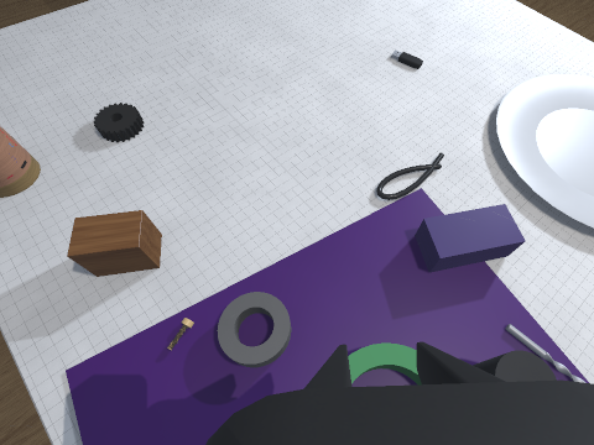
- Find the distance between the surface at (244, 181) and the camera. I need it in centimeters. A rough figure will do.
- 39 cm, roughly.
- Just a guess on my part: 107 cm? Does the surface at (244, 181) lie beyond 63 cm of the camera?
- No
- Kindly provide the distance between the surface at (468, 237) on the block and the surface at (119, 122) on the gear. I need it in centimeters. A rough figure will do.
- Approximately 39 cm.
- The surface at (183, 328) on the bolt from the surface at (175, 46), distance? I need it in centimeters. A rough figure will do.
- Close to 40 cm.
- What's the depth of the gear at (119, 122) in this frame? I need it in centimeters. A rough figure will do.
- Somewhere near 42 cm.
